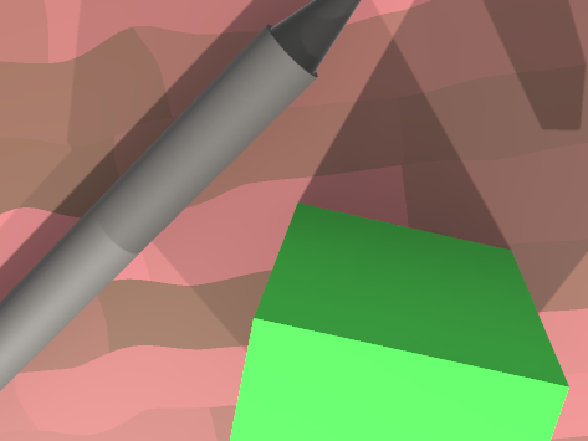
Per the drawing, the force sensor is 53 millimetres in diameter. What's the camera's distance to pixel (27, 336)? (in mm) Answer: 134
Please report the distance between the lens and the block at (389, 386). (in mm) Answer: 90
